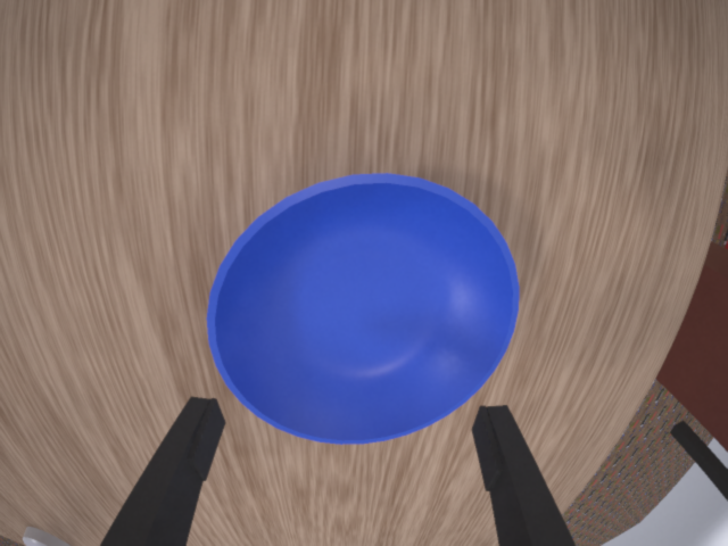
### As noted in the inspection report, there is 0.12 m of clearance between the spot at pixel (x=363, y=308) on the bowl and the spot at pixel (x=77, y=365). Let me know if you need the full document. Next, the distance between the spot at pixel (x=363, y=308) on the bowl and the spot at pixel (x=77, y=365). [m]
0.12 m

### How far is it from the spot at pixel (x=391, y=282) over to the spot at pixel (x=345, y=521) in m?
0.163 m

